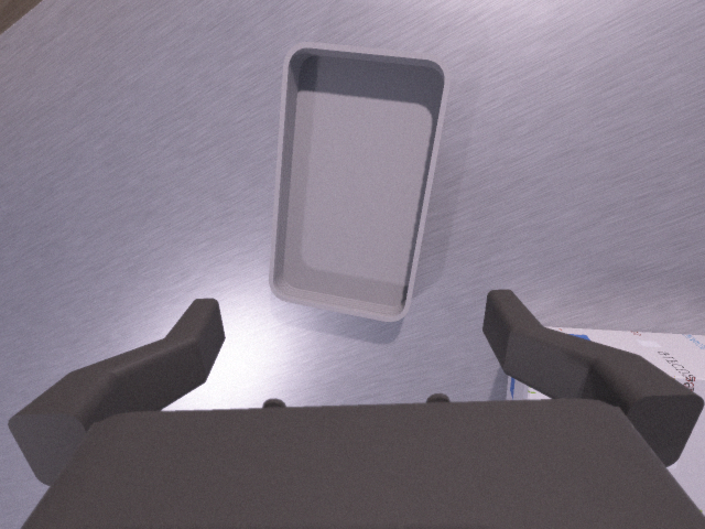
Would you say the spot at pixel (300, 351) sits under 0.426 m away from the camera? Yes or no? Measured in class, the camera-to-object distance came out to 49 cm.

no

